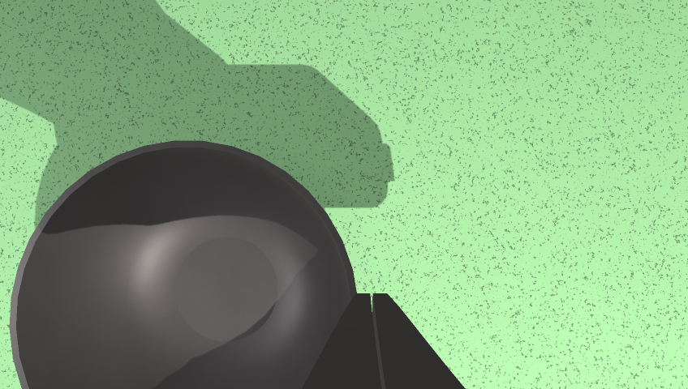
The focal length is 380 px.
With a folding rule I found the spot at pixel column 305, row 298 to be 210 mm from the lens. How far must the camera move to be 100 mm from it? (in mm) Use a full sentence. It works out to 110 mm.
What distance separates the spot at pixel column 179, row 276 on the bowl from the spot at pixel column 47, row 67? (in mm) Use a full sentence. The straight-line distance between the spot at pixel column 179, row 276 on the bowl and the spot at pixel column 47, row 67 is 154 mm.
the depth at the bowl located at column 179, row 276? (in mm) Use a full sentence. The z-distance from the camera to the bowl located at column 179, row 276 is 219 mm.
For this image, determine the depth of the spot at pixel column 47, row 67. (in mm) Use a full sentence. The camera depth at the spot at pixel column 47, row 67 is 232 mm.
